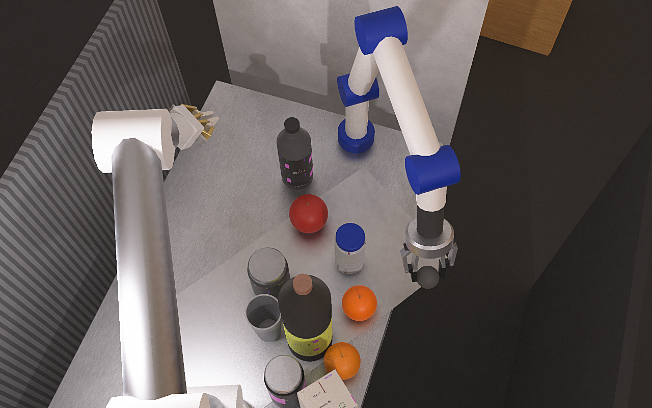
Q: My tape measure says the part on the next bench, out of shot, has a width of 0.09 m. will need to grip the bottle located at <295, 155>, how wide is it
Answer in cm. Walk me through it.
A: Depth ~ 137.8 cm
Edges: (278, 154), (311, 152)
Size in the image = sqrt((311 - 278)**2 + (154 - 152)**2) = 33 px
Focal length ~ 680 px
True size = depth * size in the image / focal length = 137.8 * 33 / 680 = 6.7 cm
